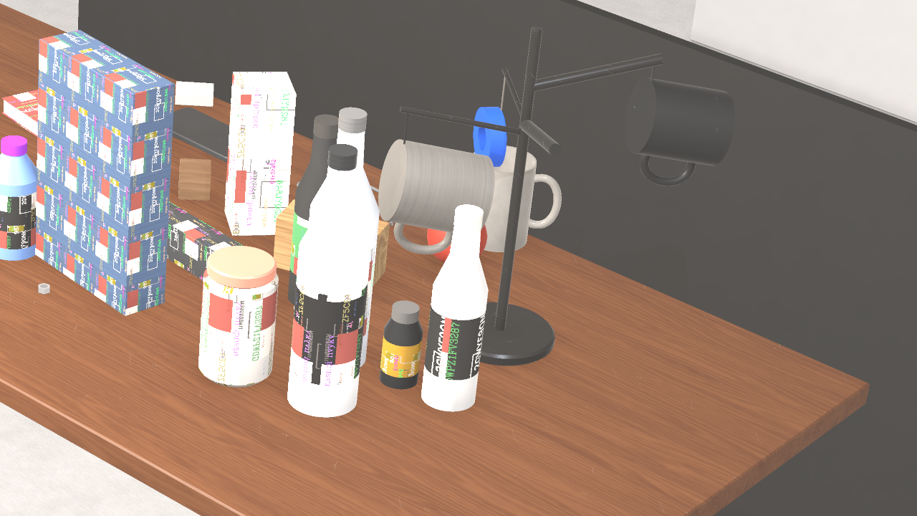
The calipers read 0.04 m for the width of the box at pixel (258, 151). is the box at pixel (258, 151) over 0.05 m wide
no

